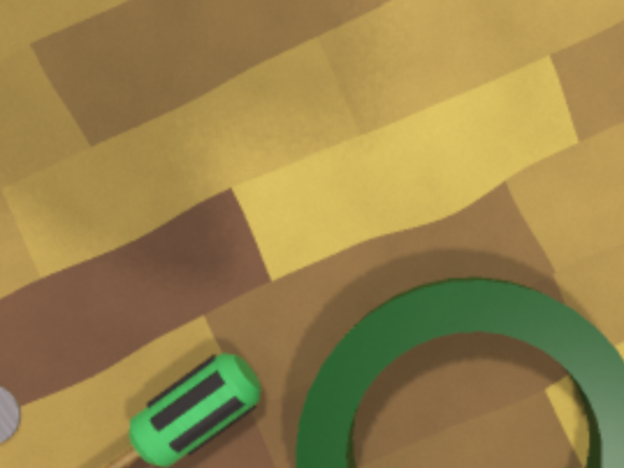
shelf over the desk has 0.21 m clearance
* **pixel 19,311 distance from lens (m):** 0.307
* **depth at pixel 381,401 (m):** 0.292
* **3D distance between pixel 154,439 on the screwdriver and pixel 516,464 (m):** 0.112
